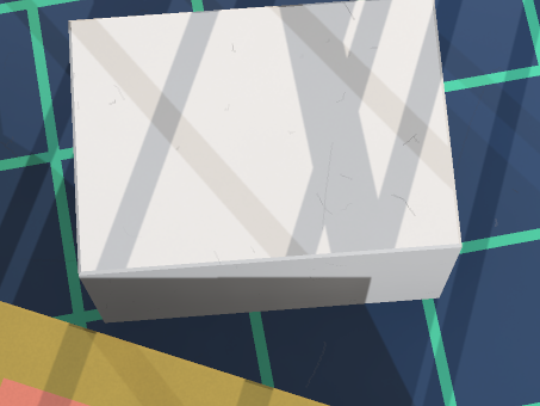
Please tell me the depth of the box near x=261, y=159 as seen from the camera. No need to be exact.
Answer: About 15 inches
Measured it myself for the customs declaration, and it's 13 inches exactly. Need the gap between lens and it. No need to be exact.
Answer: 13 inches
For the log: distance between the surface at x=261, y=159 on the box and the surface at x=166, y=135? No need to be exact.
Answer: About 1 inch
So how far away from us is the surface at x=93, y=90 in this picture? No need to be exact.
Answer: About 13 inches
